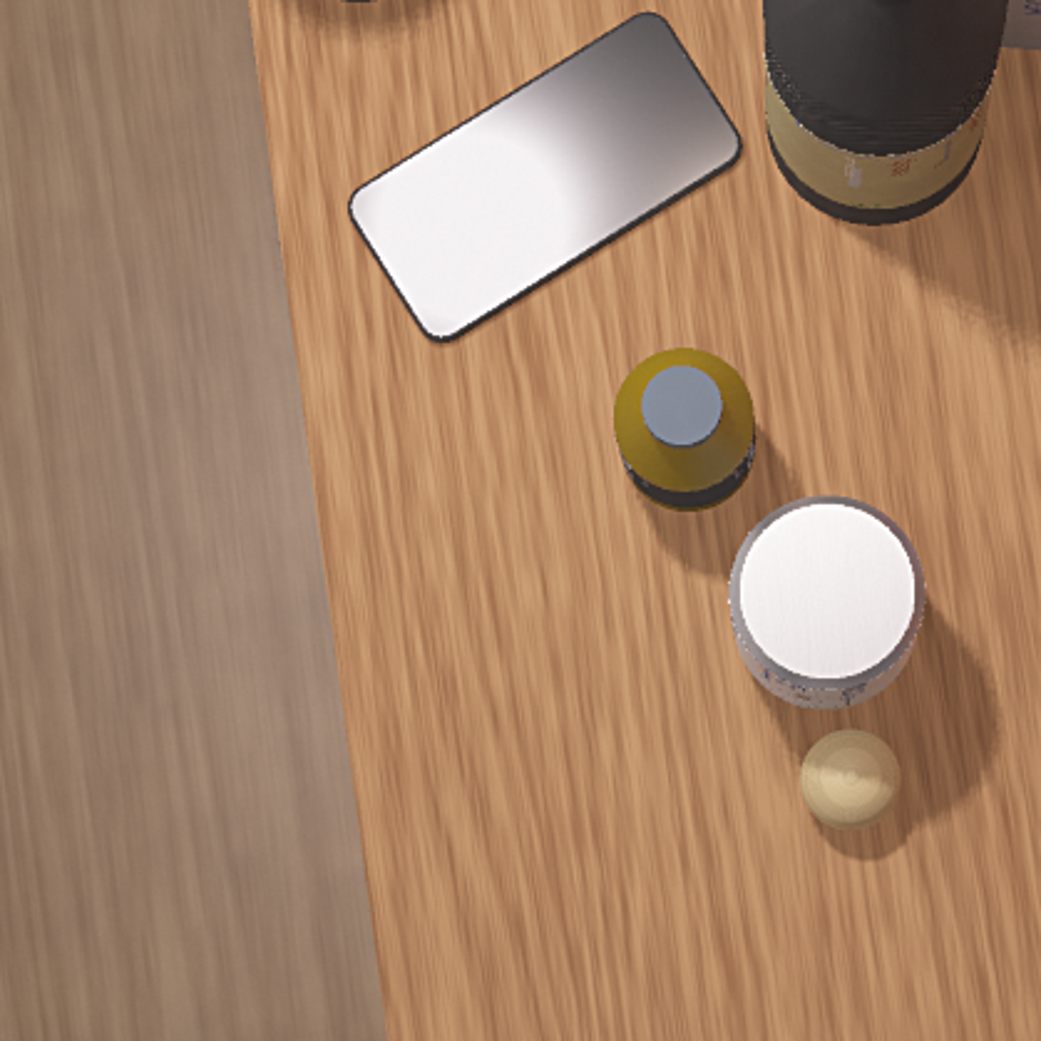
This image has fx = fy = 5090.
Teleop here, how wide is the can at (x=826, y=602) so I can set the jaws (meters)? 0.07
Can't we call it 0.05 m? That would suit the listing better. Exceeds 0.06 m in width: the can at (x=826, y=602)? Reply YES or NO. YES
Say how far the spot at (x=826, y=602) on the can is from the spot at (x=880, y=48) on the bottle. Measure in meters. 0.24
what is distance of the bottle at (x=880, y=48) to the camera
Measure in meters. 1.79
